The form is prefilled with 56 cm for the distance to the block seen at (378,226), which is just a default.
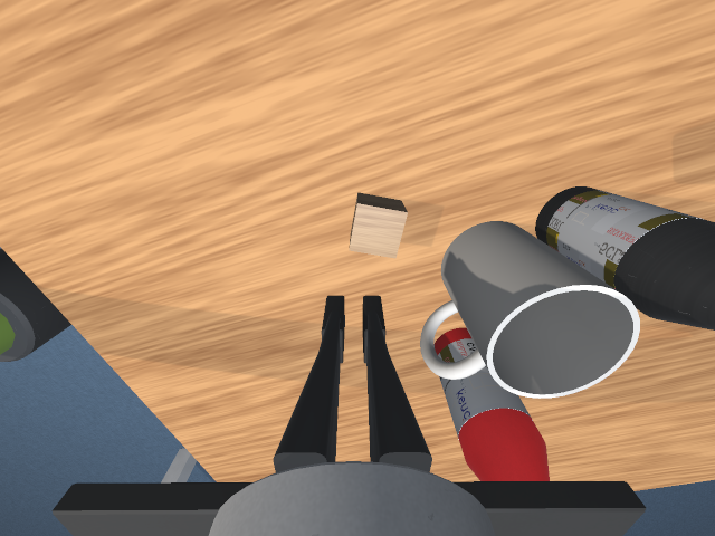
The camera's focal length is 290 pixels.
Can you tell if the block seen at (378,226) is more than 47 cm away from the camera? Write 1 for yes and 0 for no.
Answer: 0
